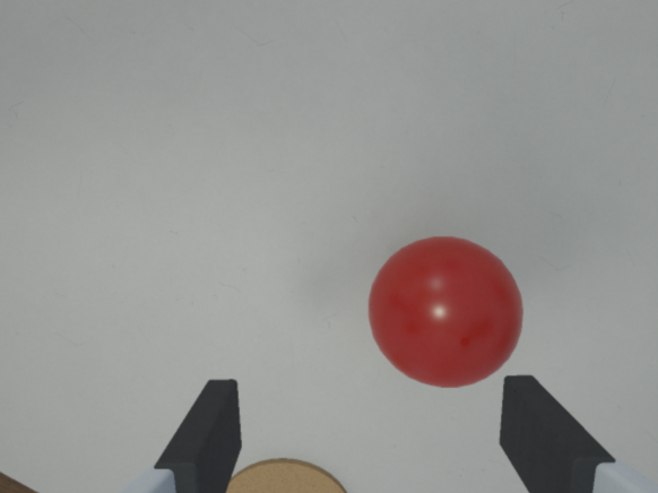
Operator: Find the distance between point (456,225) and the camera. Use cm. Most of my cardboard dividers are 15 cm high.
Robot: 20.2 cm
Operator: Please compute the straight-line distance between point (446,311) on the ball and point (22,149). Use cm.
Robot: 21.6 cm
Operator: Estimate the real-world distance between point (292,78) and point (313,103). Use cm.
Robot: 1.5 cm
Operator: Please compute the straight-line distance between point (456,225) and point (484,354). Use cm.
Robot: 7.7 cm
